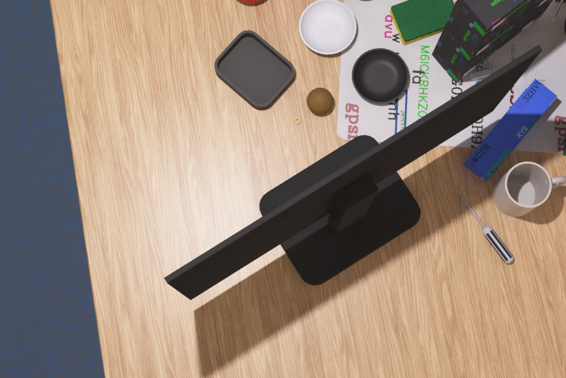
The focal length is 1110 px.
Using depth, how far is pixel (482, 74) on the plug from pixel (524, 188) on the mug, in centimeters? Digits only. 20
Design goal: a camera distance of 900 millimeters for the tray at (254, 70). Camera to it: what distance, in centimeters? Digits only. 182
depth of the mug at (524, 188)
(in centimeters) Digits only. 178
